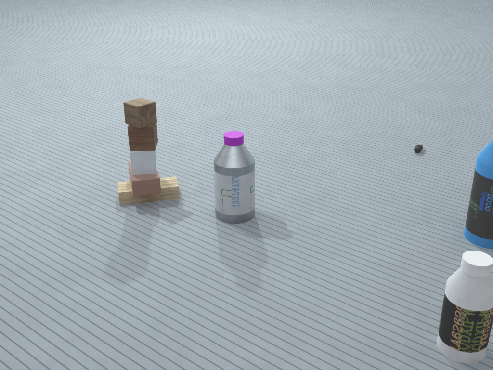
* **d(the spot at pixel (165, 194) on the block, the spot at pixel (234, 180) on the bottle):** 0.156 metres.
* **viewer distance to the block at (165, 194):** 0.991 metres.
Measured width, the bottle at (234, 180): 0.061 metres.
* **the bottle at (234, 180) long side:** 0.144 metres.
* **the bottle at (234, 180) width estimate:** 0.061 metres.
